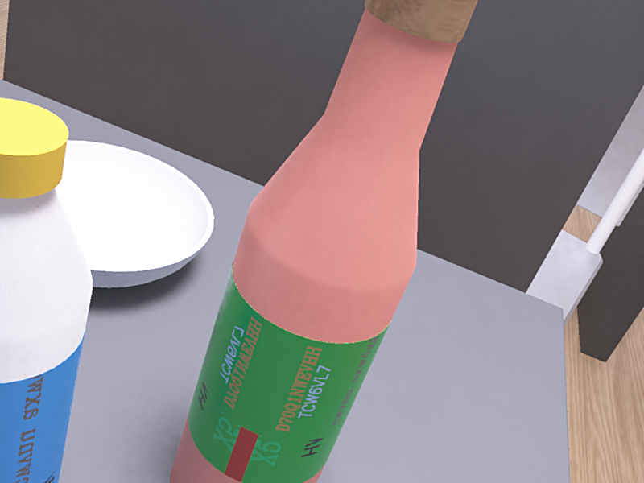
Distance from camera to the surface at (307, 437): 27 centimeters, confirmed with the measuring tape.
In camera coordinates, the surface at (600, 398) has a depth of 186.1 centimeters.
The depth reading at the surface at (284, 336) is 24.3 centimeters.
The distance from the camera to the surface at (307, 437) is 27 centimeters.
